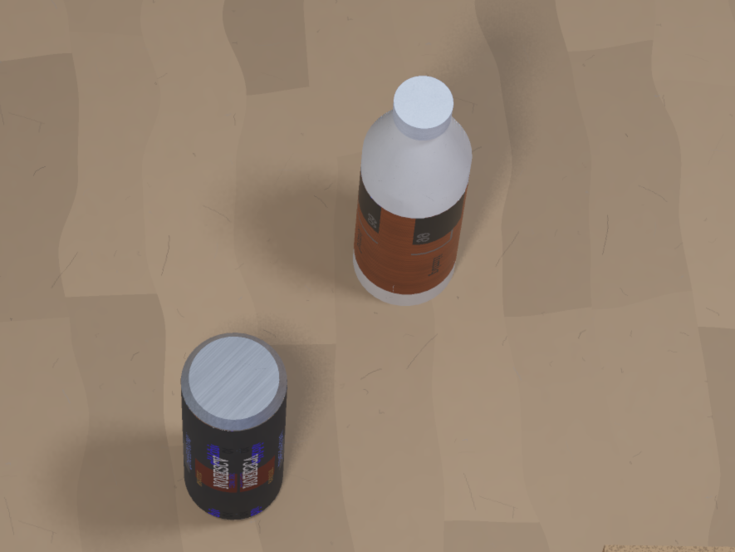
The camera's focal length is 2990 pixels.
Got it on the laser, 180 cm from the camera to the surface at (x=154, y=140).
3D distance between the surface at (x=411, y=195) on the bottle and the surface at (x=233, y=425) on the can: 17 cm.
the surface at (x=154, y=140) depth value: 180 cm.
